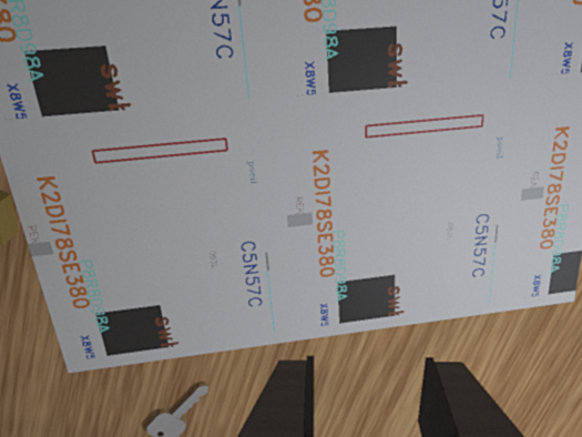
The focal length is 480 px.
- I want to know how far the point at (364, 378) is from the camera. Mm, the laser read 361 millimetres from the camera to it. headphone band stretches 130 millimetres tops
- 361 millimetres
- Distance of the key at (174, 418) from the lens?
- 348 millimetres
